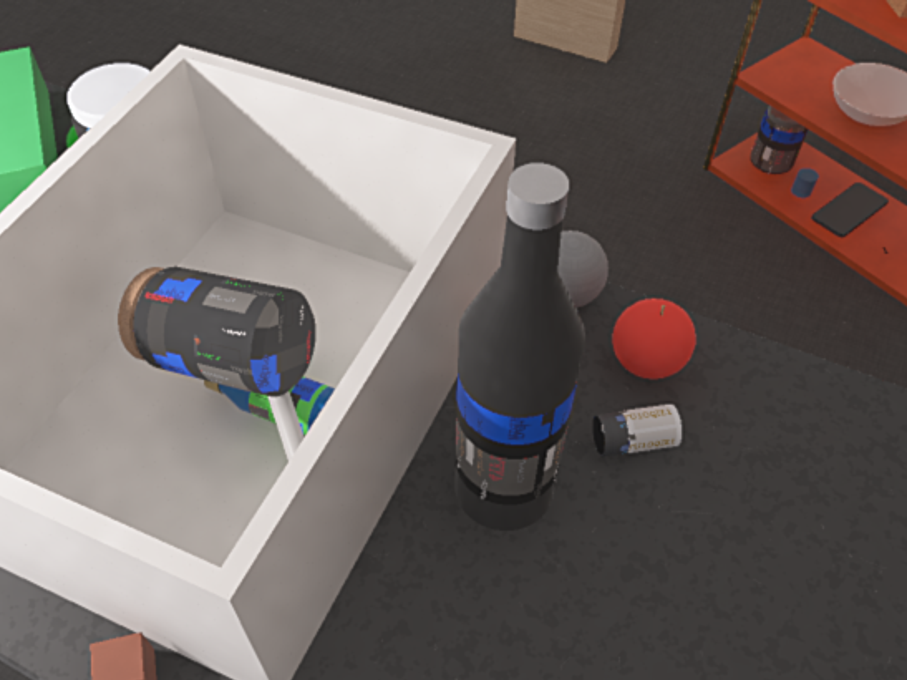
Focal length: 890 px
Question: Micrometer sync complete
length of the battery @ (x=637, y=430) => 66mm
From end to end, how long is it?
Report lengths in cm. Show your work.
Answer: Physical size ≈ 6.6 cm (your figure)
So the length is 6.6 cm.
